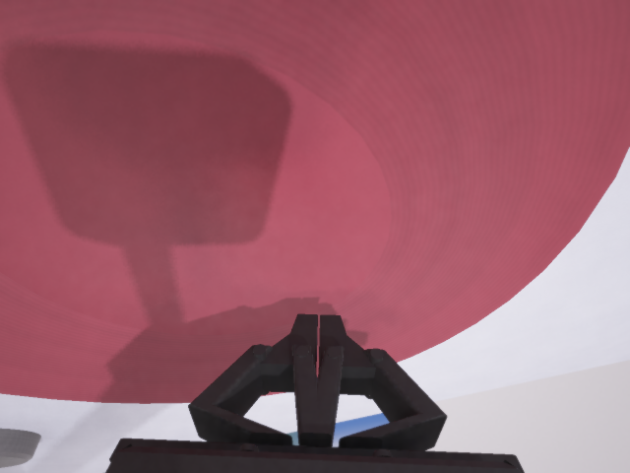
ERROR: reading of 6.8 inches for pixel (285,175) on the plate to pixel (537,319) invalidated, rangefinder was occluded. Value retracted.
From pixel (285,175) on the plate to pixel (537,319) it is 8.9 inches.
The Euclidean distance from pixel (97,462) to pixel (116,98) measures 25 inches.
